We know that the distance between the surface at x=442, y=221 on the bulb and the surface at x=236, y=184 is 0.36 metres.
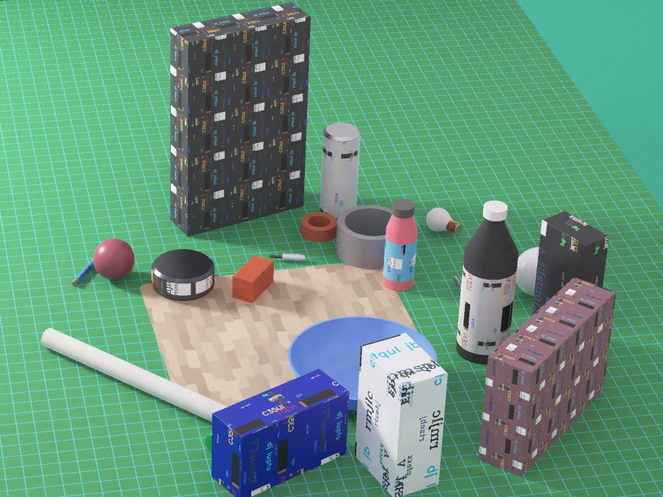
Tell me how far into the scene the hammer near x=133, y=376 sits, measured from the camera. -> Roughly 3.14 metres
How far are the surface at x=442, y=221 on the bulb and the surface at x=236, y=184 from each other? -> 0.36 metres
